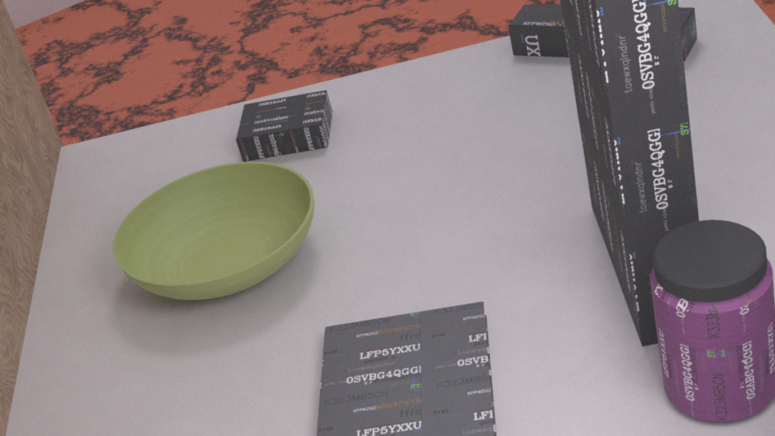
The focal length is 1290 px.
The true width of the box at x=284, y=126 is 9.6 centimeters.
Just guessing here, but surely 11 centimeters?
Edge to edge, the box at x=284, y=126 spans 9.6 centimeters.
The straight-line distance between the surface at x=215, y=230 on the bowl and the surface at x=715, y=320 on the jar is 53.2 centimeters.
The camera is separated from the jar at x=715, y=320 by 82.2 centimeters.
